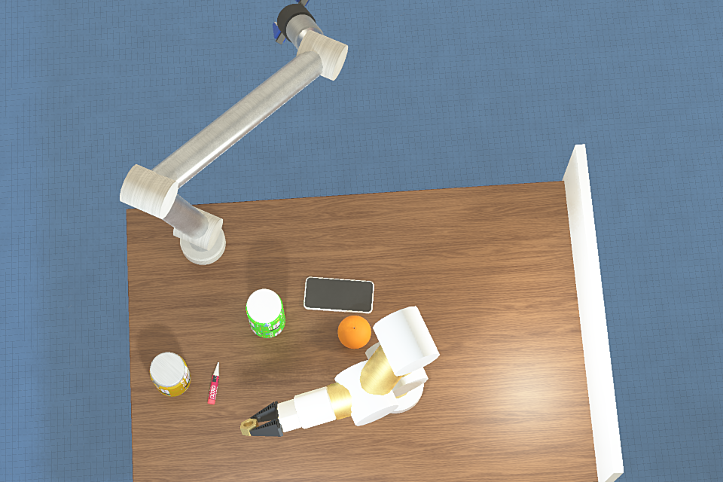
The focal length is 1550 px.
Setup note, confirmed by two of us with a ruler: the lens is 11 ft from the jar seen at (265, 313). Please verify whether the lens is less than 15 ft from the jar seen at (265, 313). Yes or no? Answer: yes
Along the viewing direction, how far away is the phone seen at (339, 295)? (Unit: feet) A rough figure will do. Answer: about 11 ft
